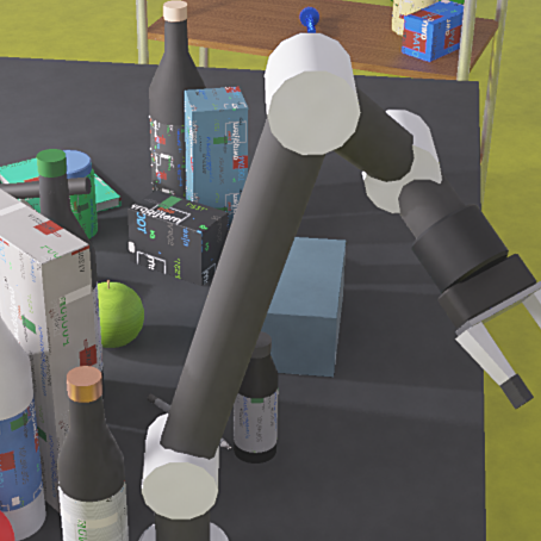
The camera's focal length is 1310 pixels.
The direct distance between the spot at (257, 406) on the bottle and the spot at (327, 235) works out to 0.503 metres.
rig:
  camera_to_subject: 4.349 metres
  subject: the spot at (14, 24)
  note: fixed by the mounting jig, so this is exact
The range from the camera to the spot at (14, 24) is 4.349 metres.
